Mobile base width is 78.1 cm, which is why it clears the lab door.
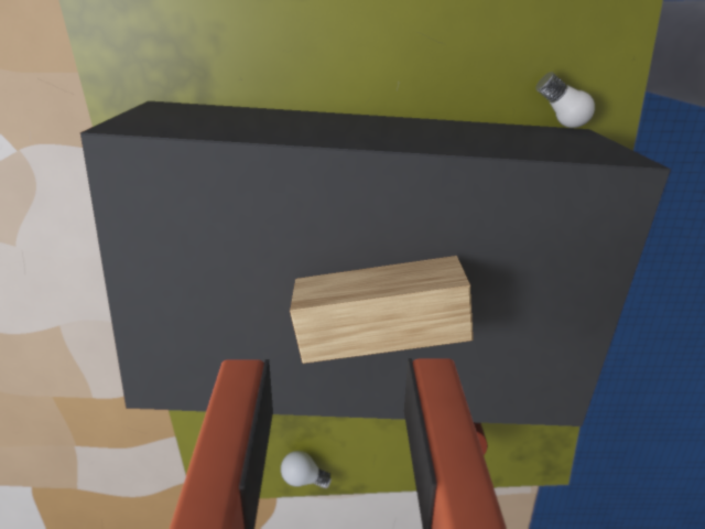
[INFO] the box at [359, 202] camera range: 22.6 cm.
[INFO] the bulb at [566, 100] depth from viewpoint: 27.4 cm.
